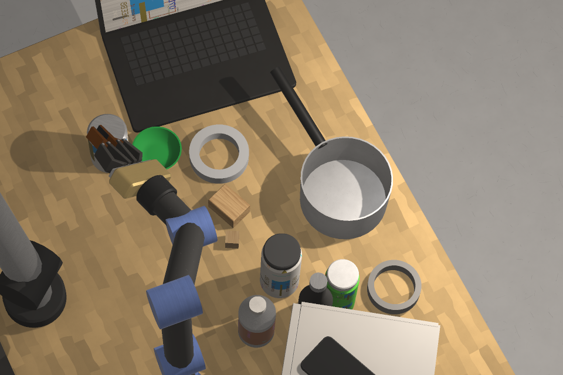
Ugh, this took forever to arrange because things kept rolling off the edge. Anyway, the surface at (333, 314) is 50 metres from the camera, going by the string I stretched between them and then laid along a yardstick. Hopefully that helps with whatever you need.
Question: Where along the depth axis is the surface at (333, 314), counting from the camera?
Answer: I think there's been a mix-up: it looks like 2.83 metres, not 50 metres.

